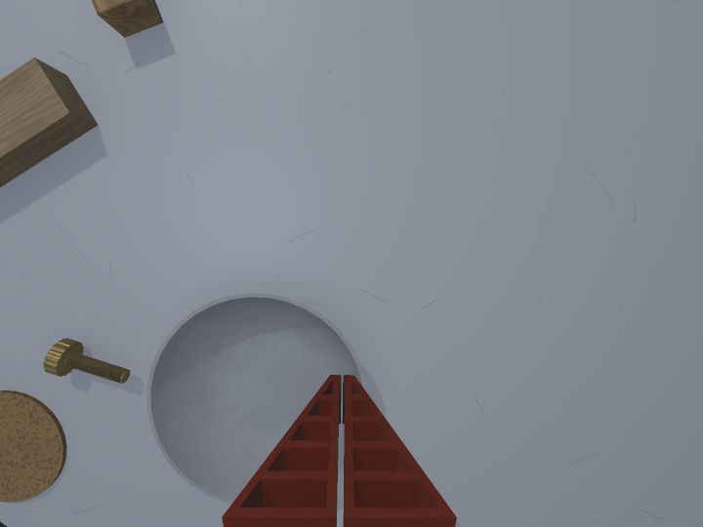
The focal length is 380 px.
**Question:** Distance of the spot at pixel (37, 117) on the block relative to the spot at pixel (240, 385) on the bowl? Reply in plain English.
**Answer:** It's about 0.254m.

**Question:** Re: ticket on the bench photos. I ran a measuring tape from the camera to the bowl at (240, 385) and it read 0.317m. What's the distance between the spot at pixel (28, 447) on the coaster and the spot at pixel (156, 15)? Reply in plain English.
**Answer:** It comes to 0.372m.

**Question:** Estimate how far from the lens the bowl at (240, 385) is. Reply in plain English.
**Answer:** No need to estimate: it's 0.317m.

